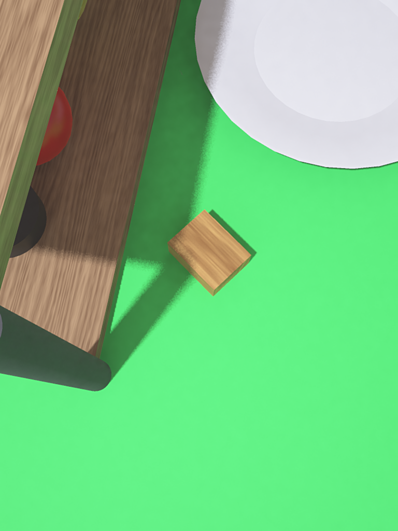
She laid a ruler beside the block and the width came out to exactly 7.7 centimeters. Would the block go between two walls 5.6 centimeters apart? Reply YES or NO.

NO.

